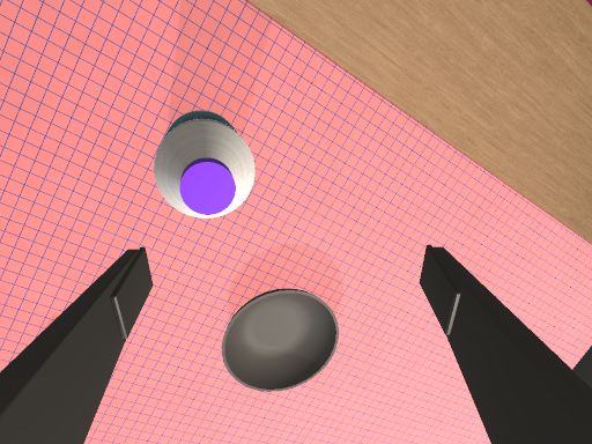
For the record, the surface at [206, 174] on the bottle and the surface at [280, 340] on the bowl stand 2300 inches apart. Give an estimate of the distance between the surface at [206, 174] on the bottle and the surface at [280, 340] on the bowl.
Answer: About 10.8 inches, going by the photo. Is 2300 inches a typo?
